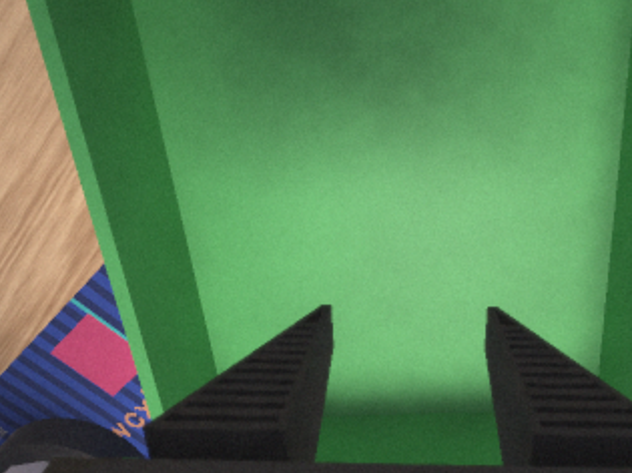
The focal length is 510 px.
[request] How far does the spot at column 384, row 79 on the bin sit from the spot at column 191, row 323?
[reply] 144 mm.
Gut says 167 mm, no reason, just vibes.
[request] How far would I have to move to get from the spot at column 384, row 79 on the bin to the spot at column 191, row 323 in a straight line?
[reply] 144 mm.
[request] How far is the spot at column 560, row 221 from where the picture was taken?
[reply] 213 mm.
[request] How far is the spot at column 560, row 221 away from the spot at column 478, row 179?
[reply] 43 mm.
